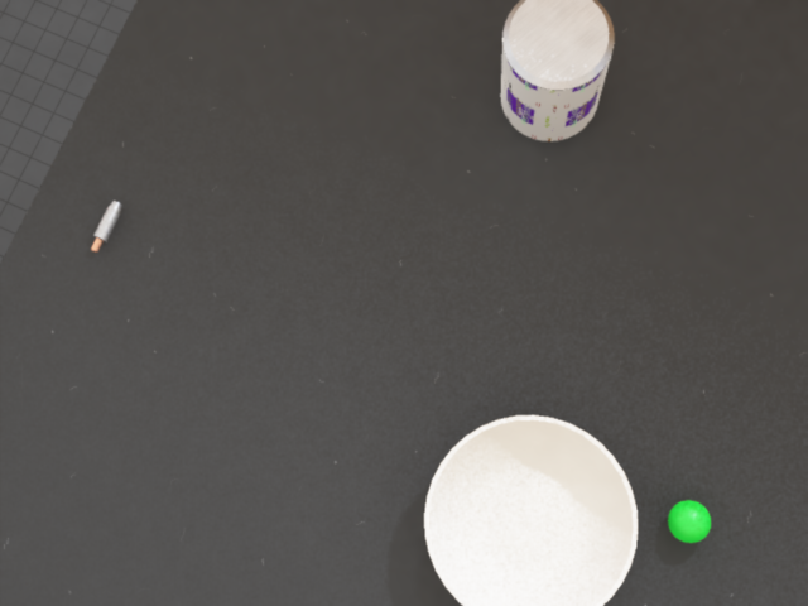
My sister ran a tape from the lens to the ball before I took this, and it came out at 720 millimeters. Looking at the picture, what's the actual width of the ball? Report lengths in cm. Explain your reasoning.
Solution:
Depth: about 72.0 cm (given)
Edge pixels: (668, 522), (710, 522)
Apparent size = 710 - 668 = 42 px
Focal length: about 1050 px
Actual size = depth * apparent size / focal length = 72.0 * 42 / 1050 = 2.9 cm
